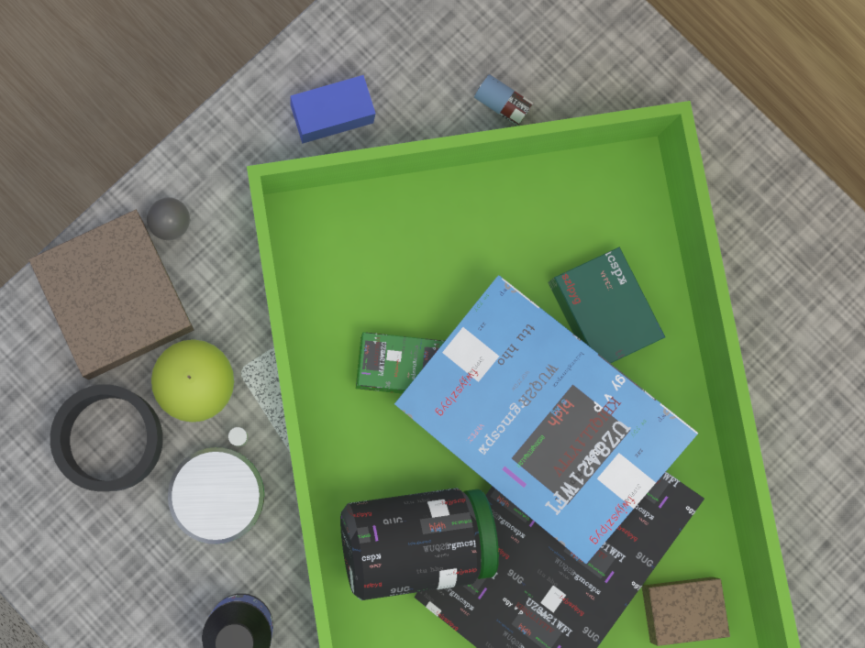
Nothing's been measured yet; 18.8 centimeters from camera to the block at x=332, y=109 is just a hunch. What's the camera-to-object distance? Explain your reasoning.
True size ≈ 4.5 cm
Endpoints: (326, 85), (339, 132)
Apparent size = √((339 − 326)² + (132 − 85)²) = 49 px
Focal length ≈ 1240 px
Distance from the camera = focal length × true size / apparent size = 1240 × 4.5 / 49 = 113.9 cm
